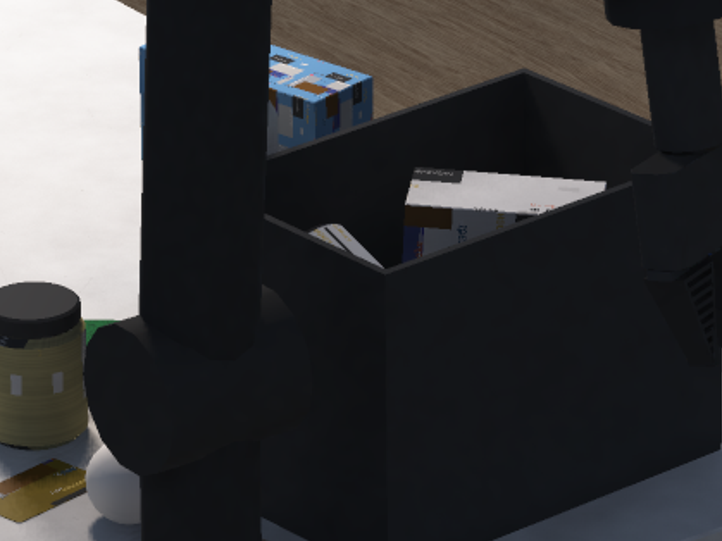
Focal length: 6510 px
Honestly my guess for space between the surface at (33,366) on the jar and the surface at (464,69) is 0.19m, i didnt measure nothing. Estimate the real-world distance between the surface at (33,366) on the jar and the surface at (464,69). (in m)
I'd say 2.97m.
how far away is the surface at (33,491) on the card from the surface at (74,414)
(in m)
I get 0.08m.
